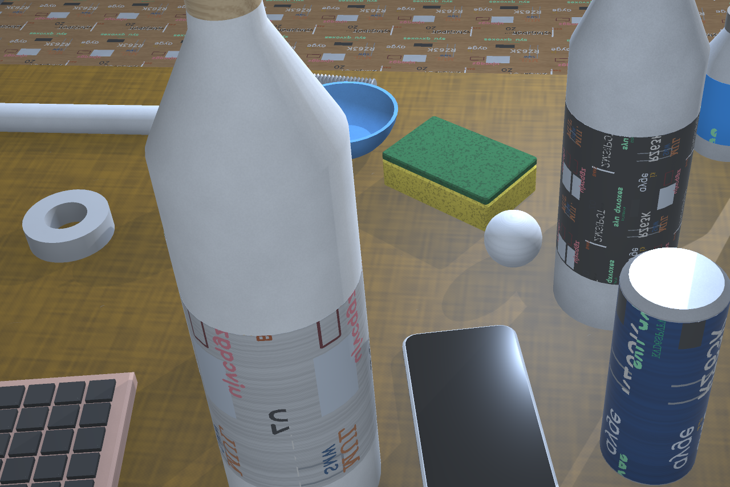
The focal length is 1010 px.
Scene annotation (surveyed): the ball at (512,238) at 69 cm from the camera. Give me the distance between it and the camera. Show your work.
Distance = 69.0 cm (from the question)
Answer: 69.0 cm
